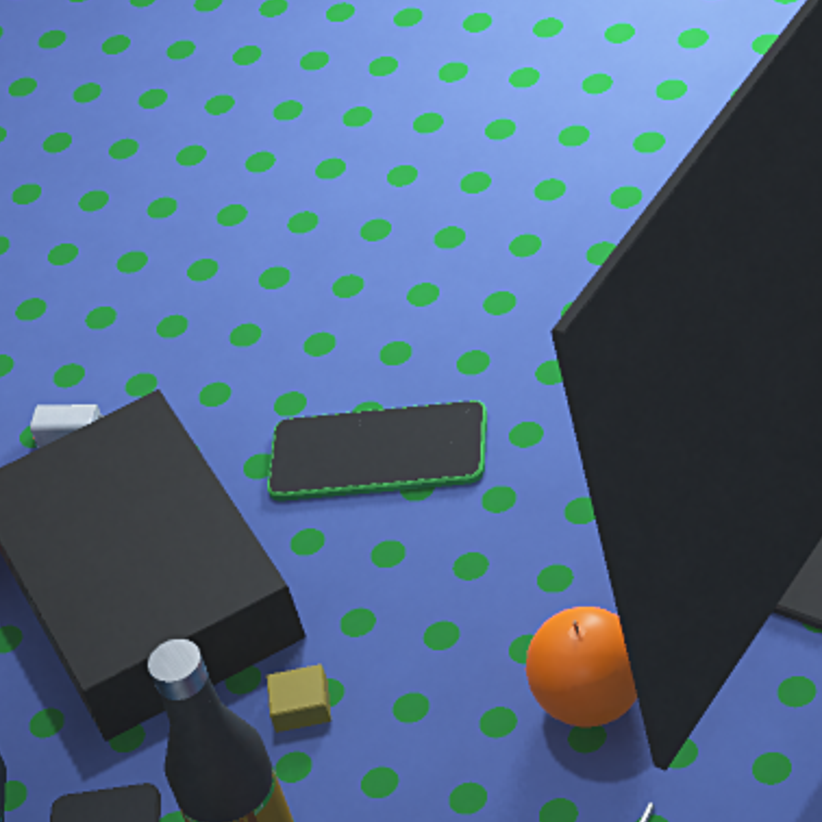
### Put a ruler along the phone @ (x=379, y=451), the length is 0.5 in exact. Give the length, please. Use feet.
About 0.5 ft, going by the photo. Is 0.5 in a typo?

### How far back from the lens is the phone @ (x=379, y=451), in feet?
6.8 ft

